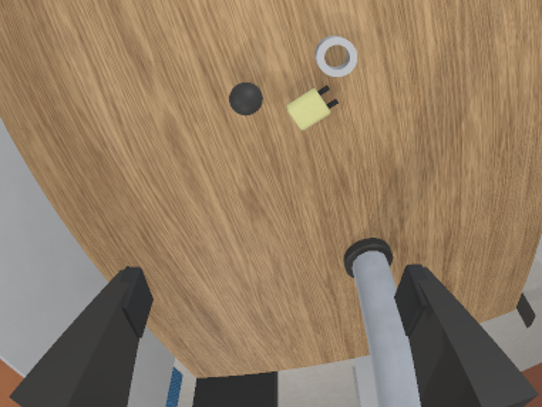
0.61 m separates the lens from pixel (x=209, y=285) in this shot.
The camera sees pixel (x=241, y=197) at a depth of 0.5 m.
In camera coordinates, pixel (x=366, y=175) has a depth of 0.47 m.
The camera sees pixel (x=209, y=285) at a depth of 0.61 m.
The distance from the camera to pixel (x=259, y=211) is 0.51 m.
